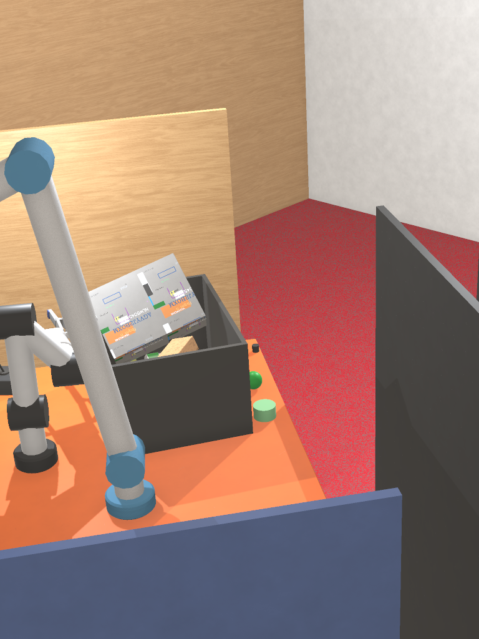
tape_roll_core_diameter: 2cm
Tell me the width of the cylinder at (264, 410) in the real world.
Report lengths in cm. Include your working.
Distance ≈ 217.8 cm
Edge pixels: (253, 410), (275, 410)
Apparent size = 275 − 253 = 22 px
Focal length ≈ 980 px
Physical size = distance × apparent size ÷ focal length = 217.8 × 22 ÷ 980 = 4.9 cm
